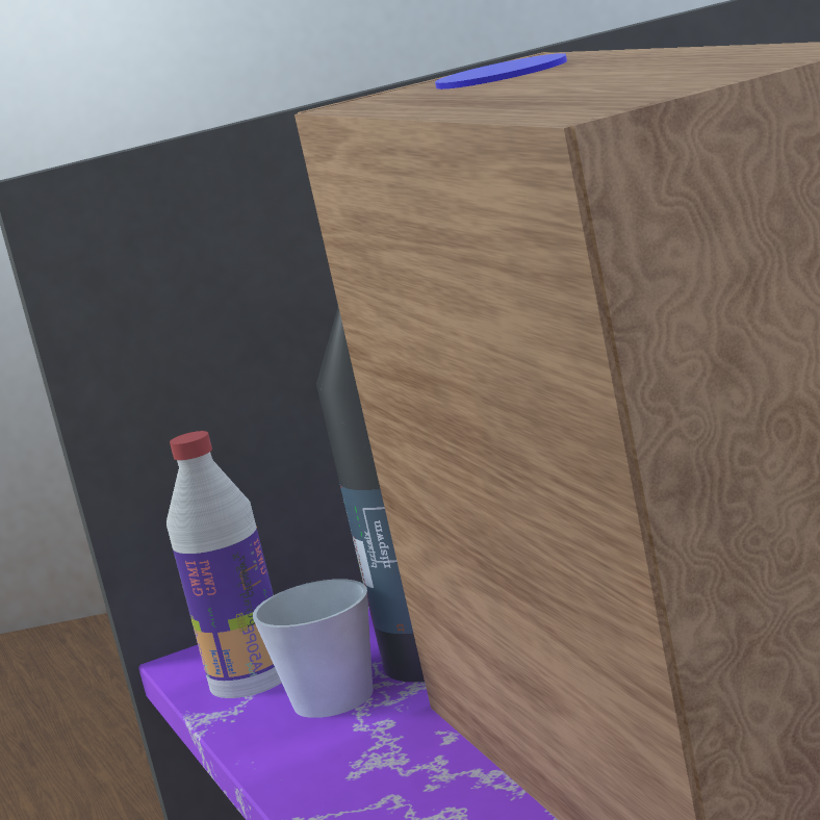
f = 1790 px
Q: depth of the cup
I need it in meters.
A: 1.297 metres
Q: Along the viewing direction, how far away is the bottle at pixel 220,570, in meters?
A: 1.363 metres
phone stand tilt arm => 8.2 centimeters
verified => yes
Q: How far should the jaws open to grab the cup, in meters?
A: 0.073 metres
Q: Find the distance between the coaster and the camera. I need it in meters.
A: 1.126 metres
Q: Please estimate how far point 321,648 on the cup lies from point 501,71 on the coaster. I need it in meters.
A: 0.44 metres
